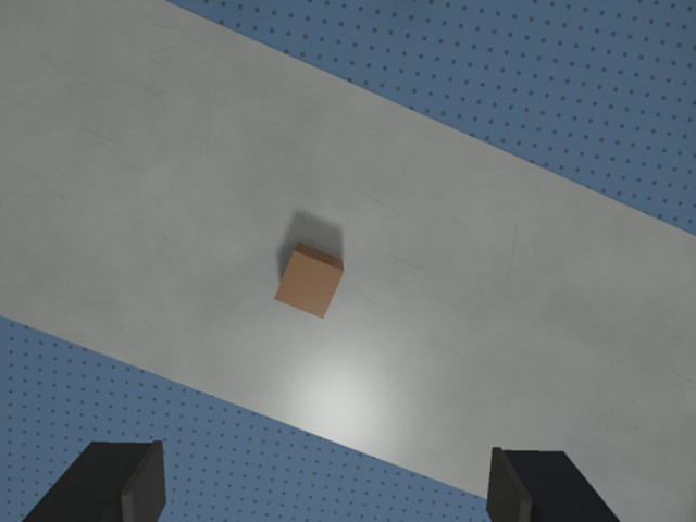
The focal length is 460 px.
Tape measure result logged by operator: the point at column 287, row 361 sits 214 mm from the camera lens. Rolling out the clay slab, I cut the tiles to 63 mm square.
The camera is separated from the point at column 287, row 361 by 214 mm.
